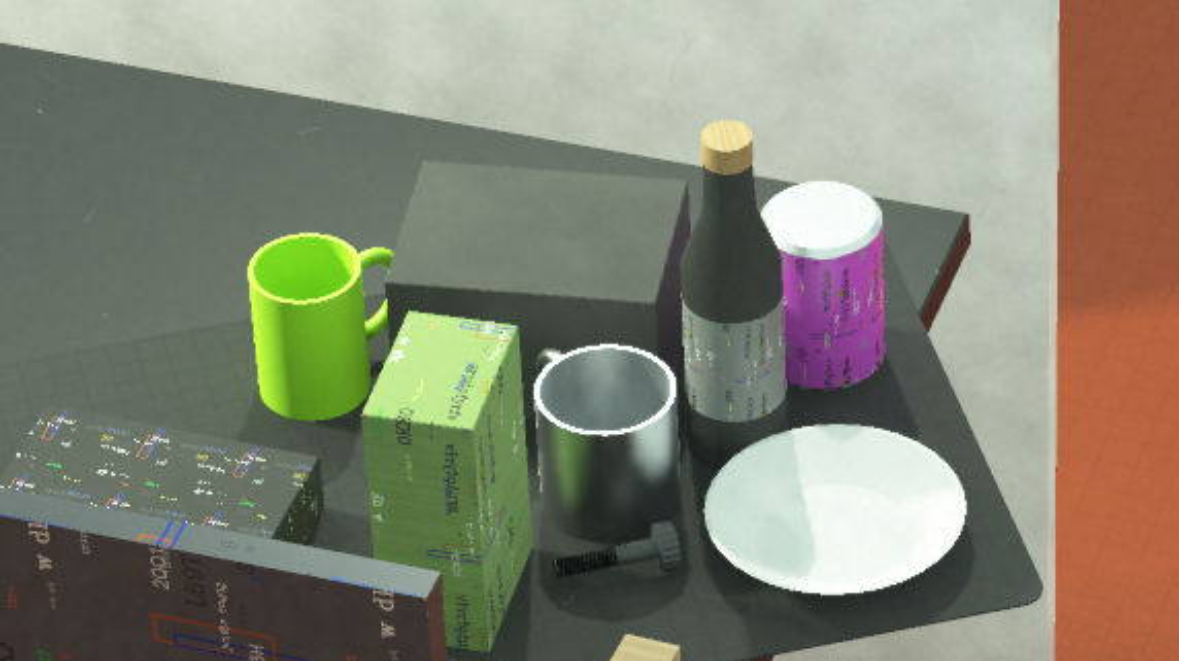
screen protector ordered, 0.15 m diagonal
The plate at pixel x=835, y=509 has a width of 0.15 m.
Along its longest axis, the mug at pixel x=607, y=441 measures 0.12 m.
